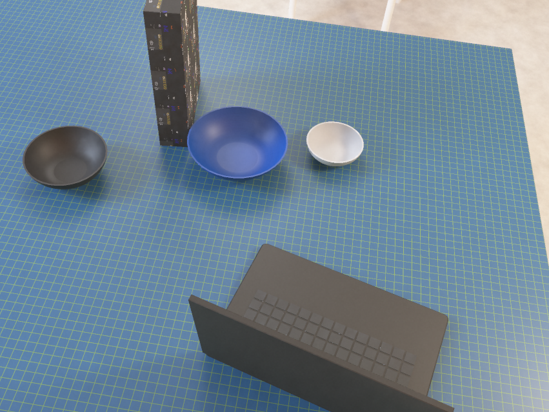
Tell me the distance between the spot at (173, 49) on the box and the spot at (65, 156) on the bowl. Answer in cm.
31.1
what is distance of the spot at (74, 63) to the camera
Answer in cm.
126.7
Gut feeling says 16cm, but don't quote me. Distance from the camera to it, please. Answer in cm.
126.7
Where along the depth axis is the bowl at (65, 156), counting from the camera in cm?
109.4
